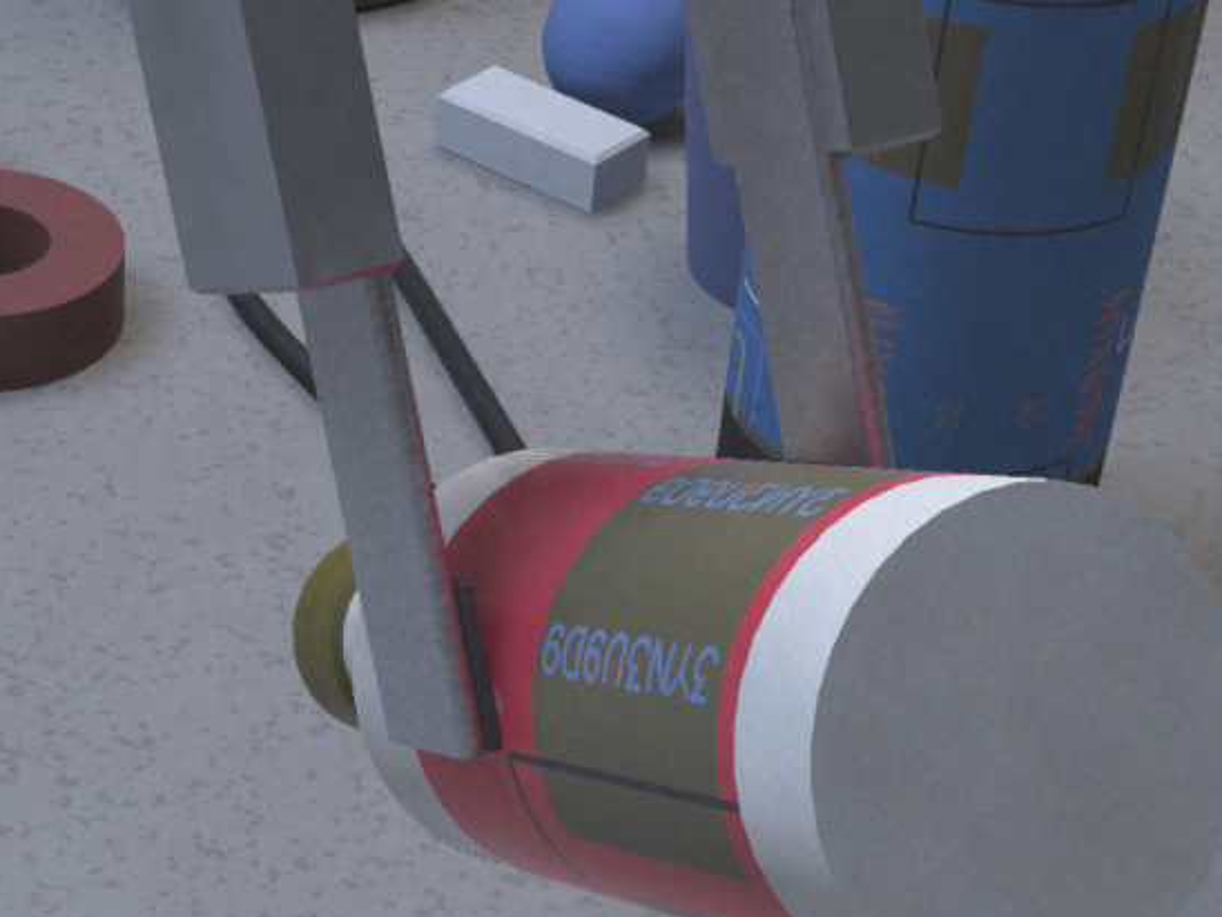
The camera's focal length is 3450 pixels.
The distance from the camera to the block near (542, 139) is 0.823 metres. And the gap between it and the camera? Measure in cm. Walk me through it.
Distance ≈ 82.3 cm (your figure)
No estimate is needed, so the answer is 82.3 cm.
